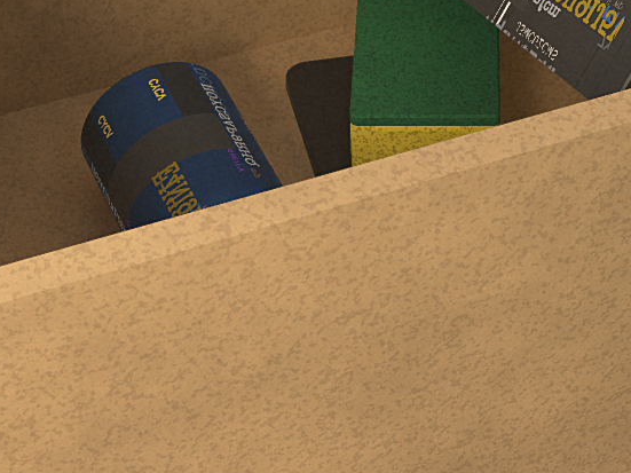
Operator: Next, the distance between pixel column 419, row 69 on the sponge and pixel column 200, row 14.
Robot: They're about 106 millimeters apart.
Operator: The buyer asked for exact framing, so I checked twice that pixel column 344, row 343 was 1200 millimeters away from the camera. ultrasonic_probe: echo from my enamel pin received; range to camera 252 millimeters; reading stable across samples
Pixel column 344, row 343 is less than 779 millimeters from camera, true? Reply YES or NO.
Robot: NO.
